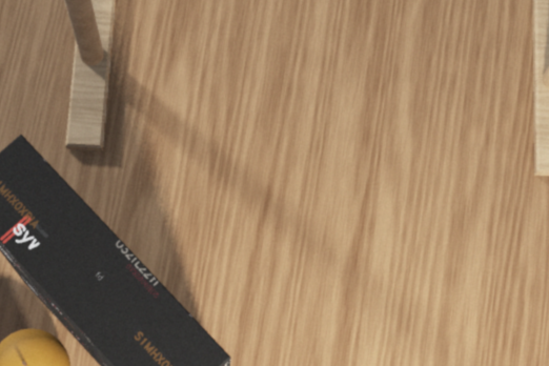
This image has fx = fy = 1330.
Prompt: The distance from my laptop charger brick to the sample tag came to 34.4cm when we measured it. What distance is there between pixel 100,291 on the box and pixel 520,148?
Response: About 46.6cm, straight-line.

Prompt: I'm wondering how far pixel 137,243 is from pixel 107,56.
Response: Around 15.9cm.

